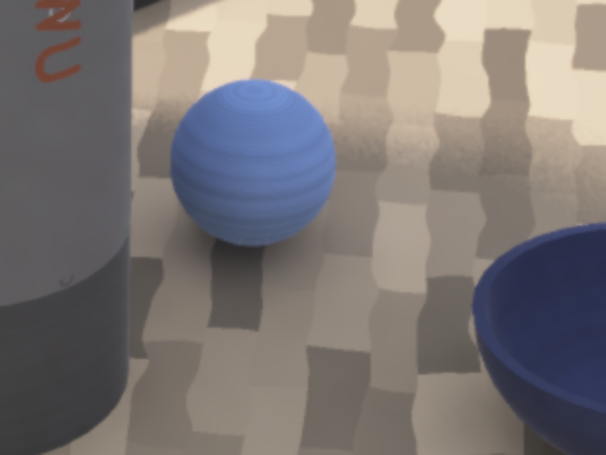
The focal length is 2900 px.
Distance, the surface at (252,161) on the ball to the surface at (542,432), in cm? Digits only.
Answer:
10.8
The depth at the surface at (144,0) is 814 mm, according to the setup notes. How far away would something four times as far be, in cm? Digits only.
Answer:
325.6
